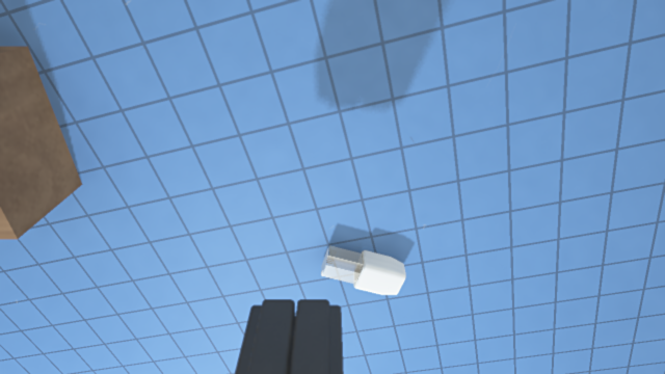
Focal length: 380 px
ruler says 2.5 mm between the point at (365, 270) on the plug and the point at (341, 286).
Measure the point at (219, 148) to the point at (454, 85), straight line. 8.7 centimeters
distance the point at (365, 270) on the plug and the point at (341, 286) I think there's been a mix-up: it looks like 2.5 centimeters, not 2.5 mm.
